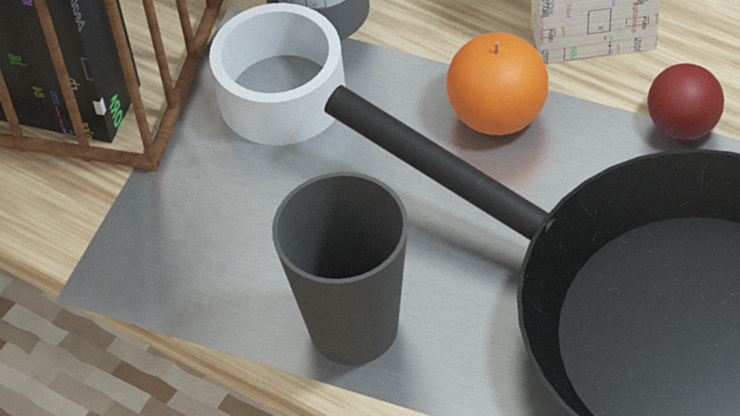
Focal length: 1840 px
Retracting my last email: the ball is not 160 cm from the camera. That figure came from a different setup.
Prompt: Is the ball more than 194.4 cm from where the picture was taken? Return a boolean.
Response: false

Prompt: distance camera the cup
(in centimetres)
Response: 118.3 cm

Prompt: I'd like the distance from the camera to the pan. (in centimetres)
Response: 121.5 cm

